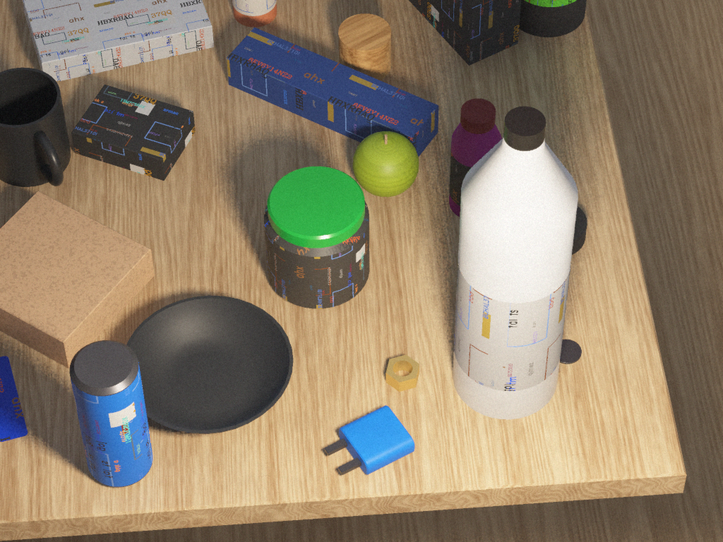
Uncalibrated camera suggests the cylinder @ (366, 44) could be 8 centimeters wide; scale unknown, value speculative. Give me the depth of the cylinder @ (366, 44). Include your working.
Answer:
Physical size ≈ 4.8 cm
Endpoints: (339, 46), (390, 46)
Size in the image = 390 - 339 = 51 px
Focal length ≈ 2050 px
Depth = focal length * physical size / size in the image = 2050 * 4.8 / 51 = 192.9 cm
